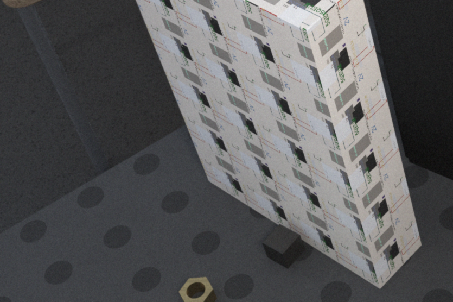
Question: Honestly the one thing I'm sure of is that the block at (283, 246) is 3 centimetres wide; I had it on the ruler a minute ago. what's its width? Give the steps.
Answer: Real size ~ 3.0 cm, as given
So the width is 3.0 cm.
